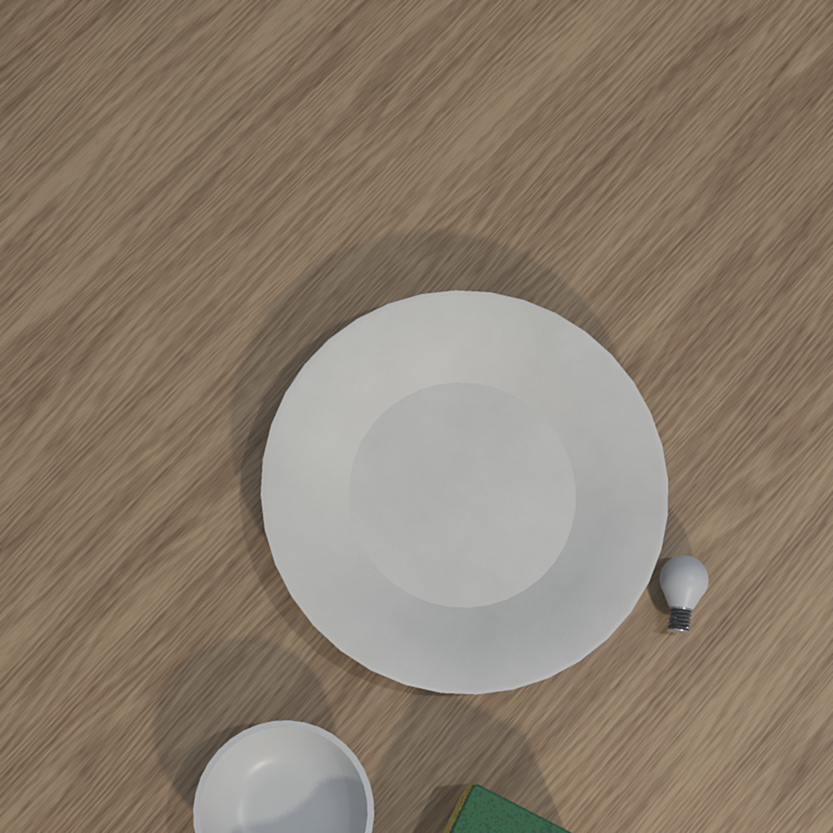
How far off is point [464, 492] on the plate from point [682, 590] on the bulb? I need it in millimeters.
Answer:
119
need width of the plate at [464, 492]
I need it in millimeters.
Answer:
202
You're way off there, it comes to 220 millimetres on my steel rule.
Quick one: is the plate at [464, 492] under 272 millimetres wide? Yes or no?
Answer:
yes
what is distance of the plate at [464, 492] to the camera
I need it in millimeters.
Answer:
911
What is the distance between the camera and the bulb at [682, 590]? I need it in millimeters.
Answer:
888
